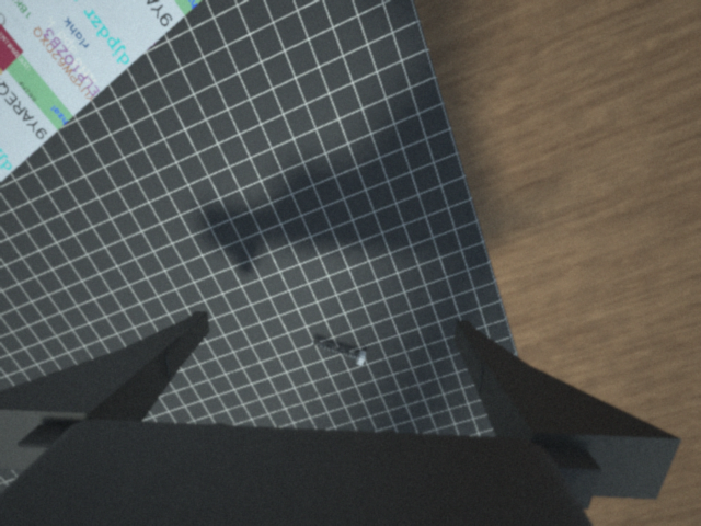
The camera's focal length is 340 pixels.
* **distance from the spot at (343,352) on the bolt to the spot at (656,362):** 1320 mm
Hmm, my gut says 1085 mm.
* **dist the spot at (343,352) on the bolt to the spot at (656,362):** 1320 mm
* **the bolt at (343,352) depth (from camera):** 170 mm
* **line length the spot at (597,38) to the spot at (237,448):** 1107 mm
